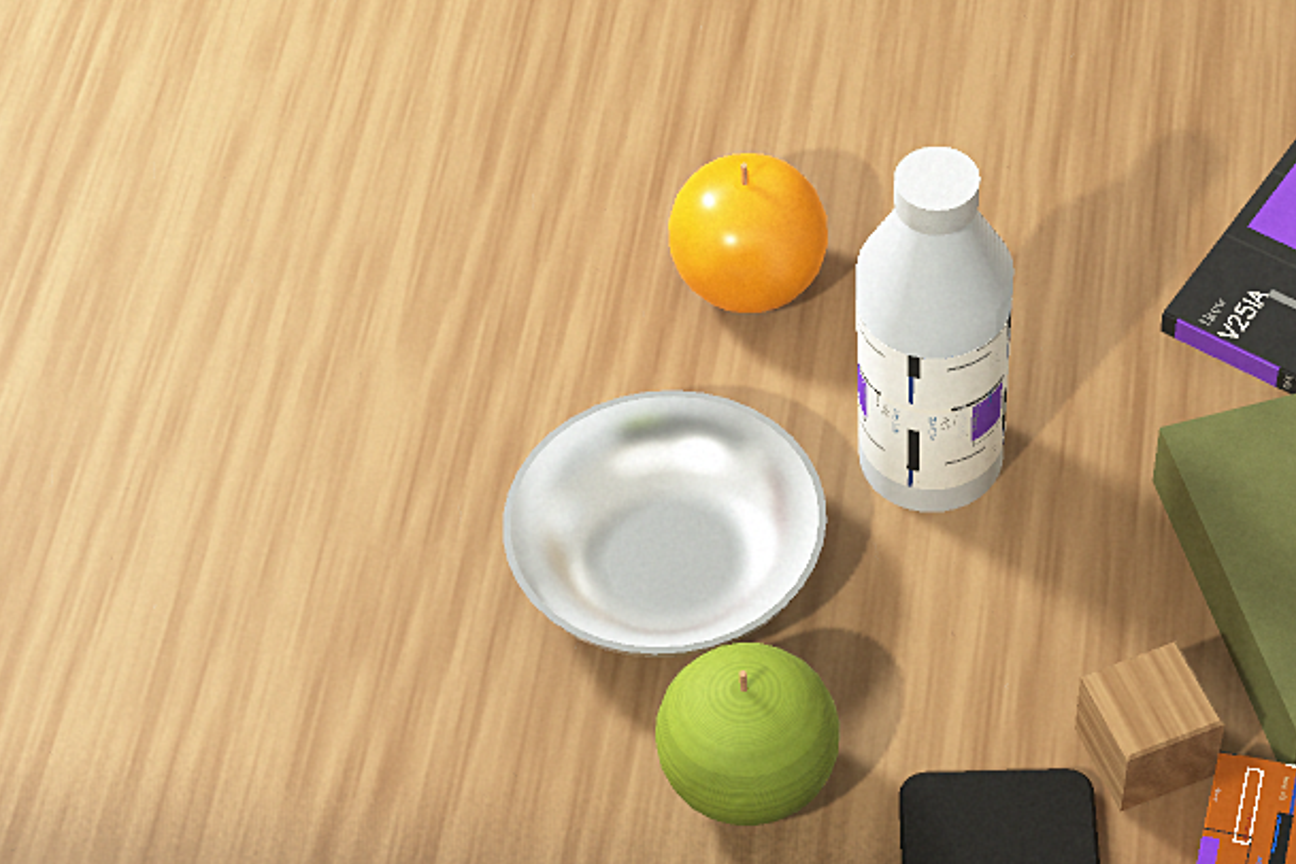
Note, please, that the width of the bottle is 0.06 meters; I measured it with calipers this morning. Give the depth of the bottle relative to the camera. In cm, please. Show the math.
Actual span ≈ 6.0 cm (from the question)
Opposite edges: (858, 329), (1009, 329)
Apparent span = 1009 - 858 = 151 px
Focal length ≈ 2820 px
Distance from the camera = focal length * actual span / apparent span = 2820 * 6.0 / 151 = 112.1 cm
